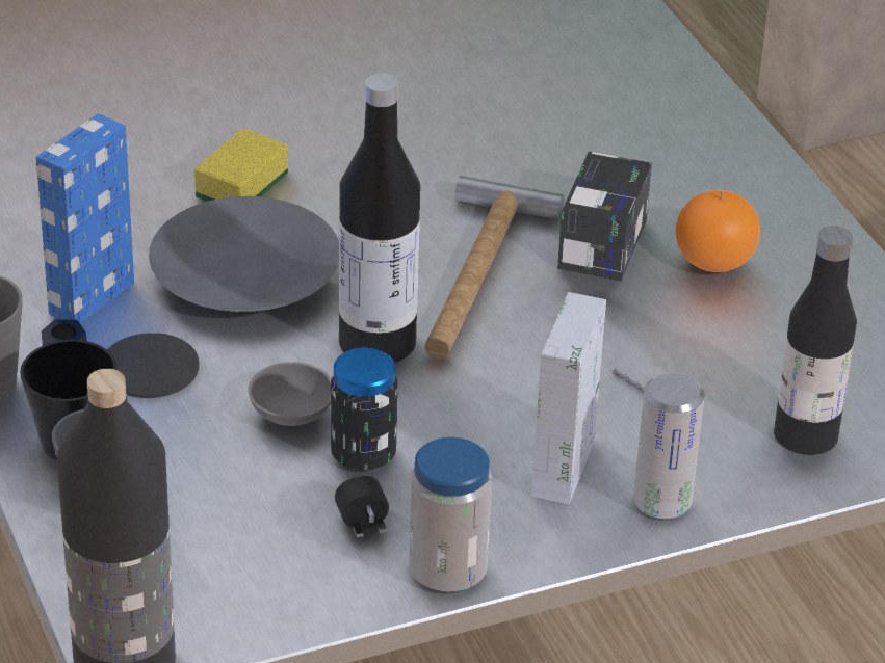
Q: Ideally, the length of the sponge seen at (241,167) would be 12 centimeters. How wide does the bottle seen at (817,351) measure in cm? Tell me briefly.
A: Somewhere near 6 cm.
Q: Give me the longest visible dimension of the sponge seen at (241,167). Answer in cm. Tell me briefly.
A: It's 10 cm long.
